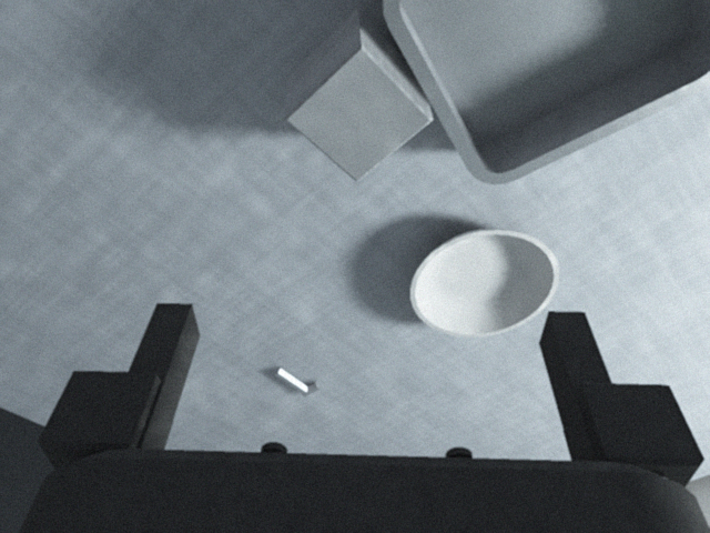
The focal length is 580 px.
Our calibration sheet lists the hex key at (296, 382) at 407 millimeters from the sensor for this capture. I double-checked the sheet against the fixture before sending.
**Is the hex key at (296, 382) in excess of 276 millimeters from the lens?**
Yes.

